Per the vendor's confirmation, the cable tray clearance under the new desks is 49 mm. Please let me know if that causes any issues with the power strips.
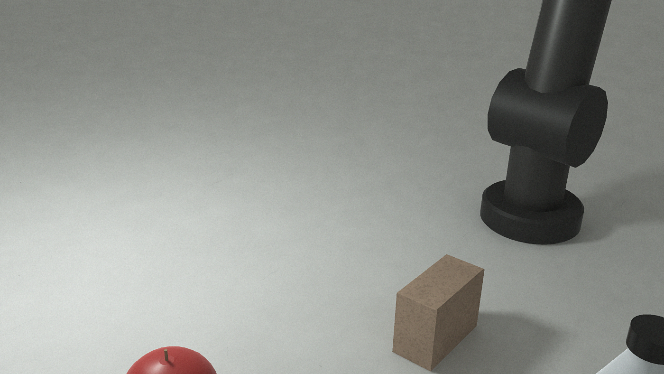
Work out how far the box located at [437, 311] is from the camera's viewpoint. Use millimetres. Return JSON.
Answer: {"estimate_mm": 611}
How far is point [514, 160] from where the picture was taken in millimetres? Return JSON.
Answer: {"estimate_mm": 867}
